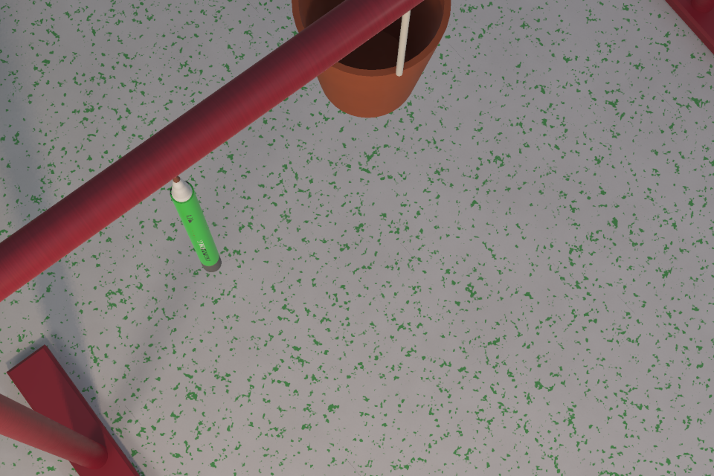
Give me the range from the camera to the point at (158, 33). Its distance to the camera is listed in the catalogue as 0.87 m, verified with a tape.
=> 0.87 m.
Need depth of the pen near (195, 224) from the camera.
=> 0.505 m.
